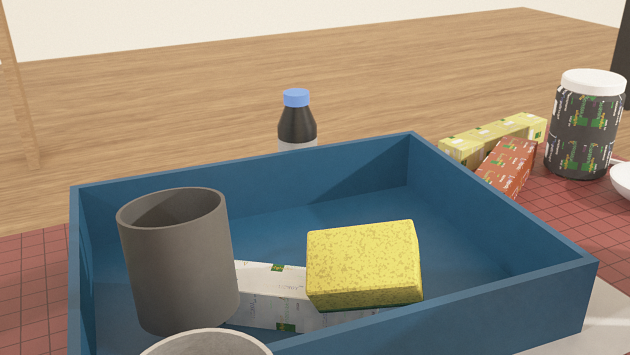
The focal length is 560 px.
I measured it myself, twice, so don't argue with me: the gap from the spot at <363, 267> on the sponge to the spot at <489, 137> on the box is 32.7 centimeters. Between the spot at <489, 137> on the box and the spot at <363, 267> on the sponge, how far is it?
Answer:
32.7 centimeters
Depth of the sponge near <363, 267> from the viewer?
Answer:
33.8 centimeters
